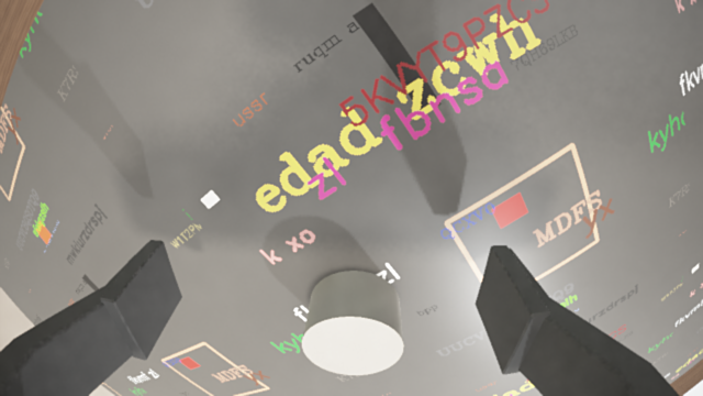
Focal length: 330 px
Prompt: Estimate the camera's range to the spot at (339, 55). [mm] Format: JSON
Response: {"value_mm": 90}

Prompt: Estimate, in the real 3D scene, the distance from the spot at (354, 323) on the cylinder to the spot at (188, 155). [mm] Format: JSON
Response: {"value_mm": 83}

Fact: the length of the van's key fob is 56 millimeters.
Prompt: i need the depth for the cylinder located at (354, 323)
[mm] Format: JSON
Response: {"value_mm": 106}

